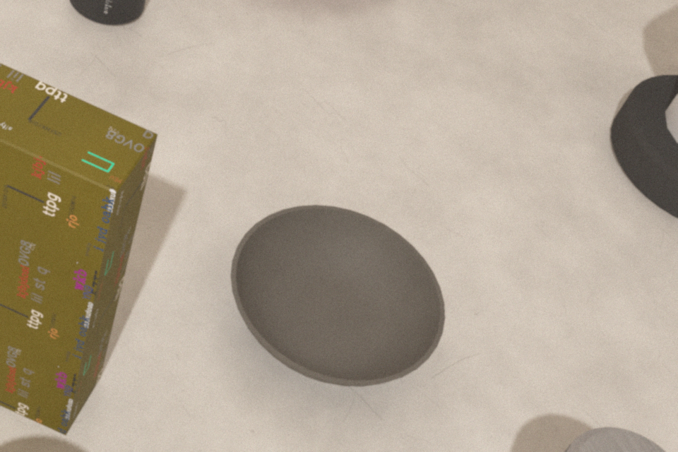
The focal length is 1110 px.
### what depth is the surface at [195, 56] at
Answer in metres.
0.77 m

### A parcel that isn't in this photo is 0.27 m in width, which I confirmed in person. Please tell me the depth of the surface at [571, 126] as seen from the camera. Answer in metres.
0.85 m

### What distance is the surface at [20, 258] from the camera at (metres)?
0.47 m

